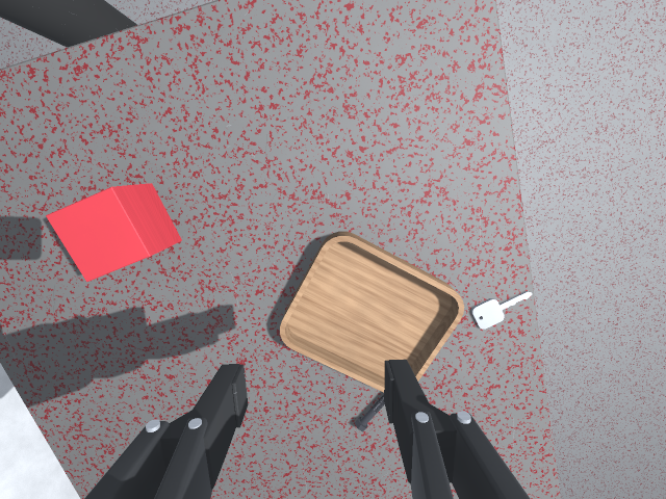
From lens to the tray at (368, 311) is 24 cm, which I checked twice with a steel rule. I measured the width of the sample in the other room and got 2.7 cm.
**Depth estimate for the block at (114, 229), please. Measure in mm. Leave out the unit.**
183

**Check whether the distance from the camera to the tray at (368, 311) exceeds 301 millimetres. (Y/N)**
N

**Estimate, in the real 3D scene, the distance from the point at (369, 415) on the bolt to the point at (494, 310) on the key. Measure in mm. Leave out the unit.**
125

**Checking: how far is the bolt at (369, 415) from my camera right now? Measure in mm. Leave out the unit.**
256

